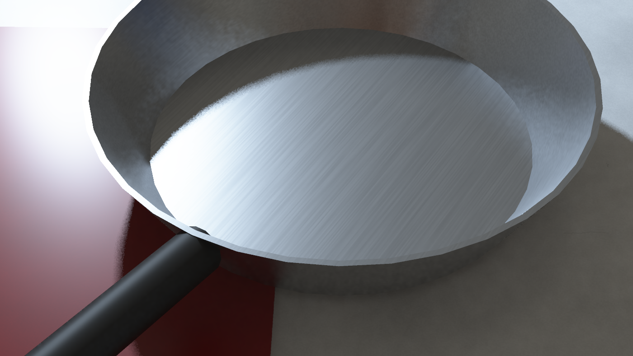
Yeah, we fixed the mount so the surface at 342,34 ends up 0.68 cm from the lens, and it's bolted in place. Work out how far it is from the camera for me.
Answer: 0.68 cm can't be right. It looks like about 0.676 metres.
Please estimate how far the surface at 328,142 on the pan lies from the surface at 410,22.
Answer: about 0.1 metres
